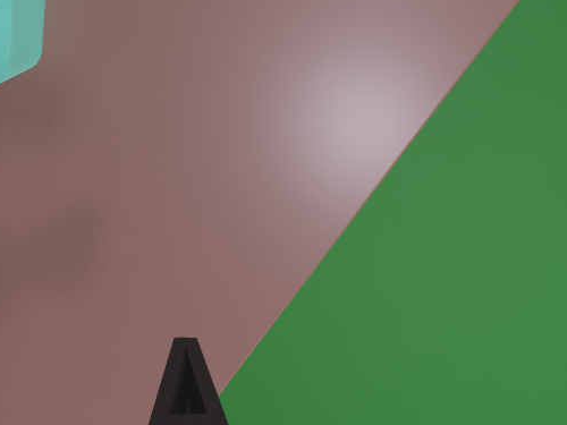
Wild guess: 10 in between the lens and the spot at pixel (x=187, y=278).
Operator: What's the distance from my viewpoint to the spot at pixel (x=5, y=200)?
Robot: 12.7 in
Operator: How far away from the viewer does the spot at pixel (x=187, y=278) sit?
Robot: 13.7 in
